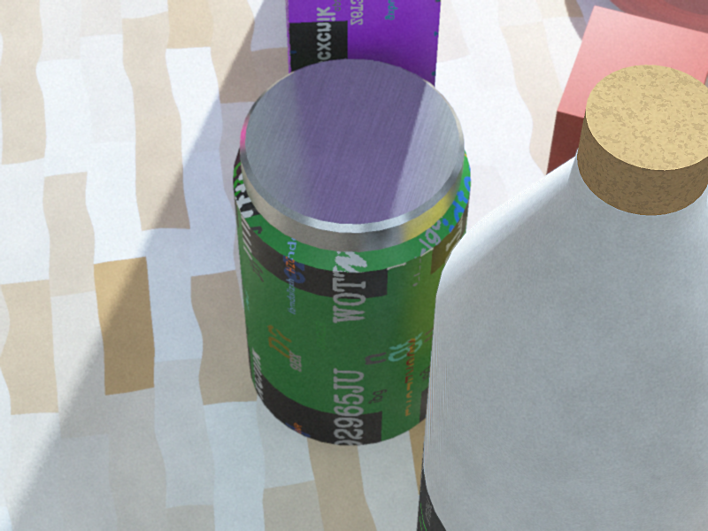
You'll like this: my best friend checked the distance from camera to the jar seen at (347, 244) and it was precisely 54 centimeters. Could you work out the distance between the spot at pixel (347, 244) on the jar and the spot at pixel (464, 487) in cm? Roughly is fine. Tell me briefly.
Straight line: 13 centimeters.
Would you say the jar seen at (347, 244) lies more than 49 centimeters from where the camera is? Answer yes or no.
Yes
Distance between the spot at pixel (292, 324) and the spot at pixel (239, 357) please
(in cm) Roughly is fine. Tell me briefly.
10 centimeters
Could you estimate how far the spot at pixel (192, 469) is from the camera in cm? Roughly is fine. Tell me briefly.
65 centimeters.
